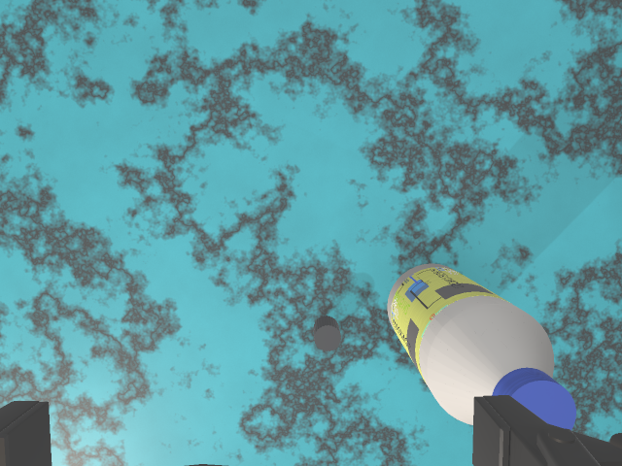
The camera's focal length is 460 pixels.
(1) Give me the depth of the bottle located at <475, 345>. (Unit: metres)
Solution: 0.22
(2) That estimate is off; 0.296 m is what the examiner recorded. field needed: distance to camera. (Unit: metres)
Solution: 0.296
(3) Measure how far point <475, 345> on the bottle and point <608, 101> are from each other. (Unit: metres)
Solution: 0.32
